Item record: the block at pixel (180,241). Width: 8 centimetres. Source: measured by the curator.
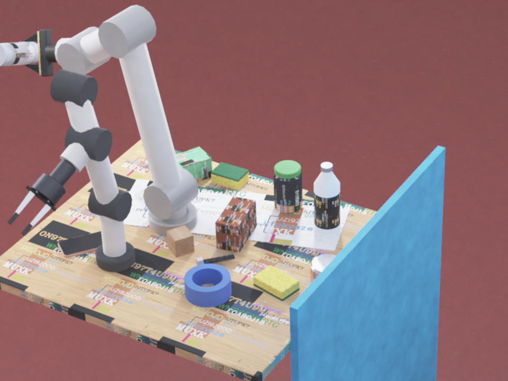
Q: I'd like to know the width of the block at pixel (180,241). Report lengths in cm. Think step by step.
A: Physical span ~ 8.0 cm (from the question)
No estimate is needed, so the answer is 8.0 cm.
